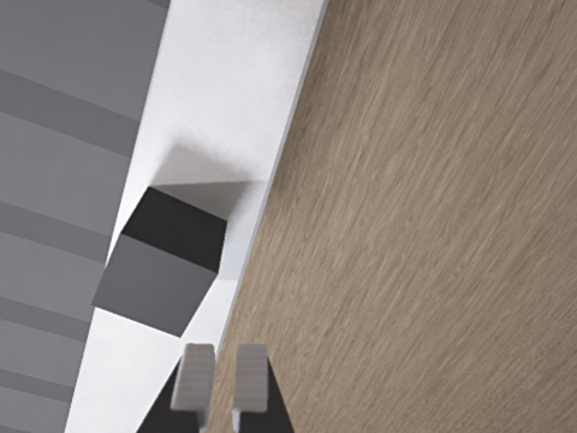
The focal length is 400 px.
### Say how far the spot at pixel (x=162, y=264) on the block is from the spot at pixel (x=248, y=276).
102.5 cm

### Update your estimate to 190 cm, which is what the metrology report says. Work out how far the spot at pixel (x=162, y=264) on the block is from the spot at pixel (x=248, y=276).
190 cm

